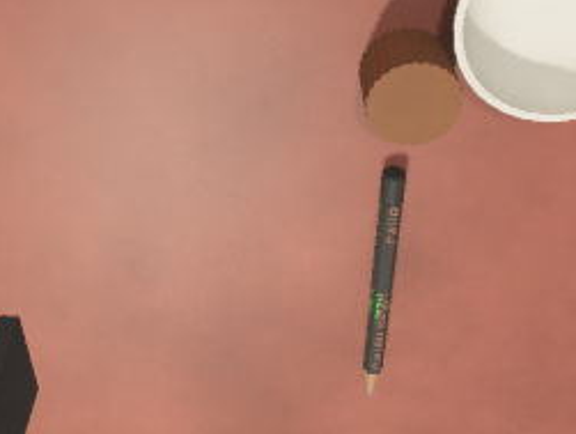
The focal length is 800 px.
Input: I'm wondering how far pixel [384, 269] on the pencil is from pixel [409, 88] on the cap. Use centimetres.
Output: 10.8 centimetres.
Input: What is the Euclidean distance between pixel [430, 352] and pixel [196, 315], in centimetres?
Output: 12.3 centimetres.
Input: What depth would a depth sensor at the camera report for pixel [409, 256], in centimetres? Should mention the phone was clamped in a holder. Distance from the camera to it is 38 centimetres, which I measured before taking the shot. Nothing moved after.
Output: 38 centimetres.
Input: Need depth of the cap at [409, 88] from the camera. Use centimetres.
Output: 28.9 centimetres.
